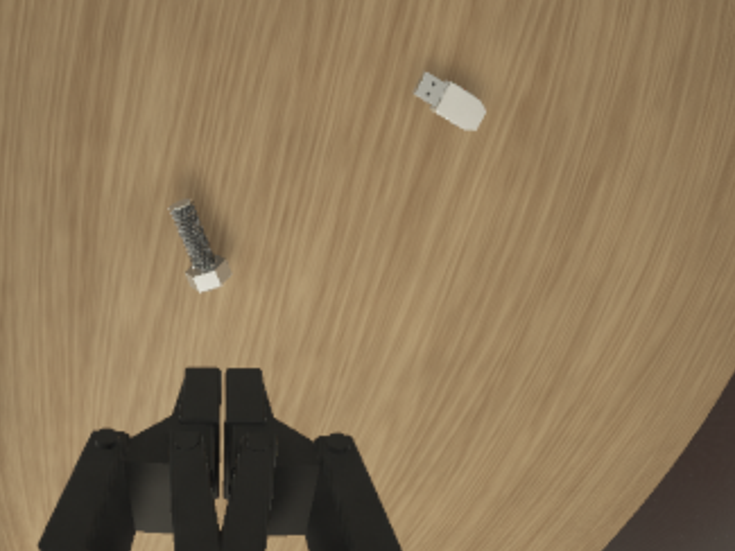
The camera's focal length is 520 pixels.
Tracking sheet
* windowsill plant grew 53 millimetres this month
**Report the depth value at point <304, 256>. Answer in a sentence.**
The camera depth at point <304, 256> is 255 millimetres.

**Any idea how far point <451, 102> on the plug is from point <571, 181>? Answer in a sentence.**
Taking depth into account, point <451, 102> on the plug and point <571, 181> are 90 millimetres apart.

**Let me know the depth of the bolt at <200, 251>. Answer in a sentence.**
The depth of the bolt at <200, 251> is 226 millimetres.

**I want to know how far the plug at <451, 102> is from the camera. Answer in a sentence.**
The plug at <451, 102> has a depth from the camera of 228 millimetres.

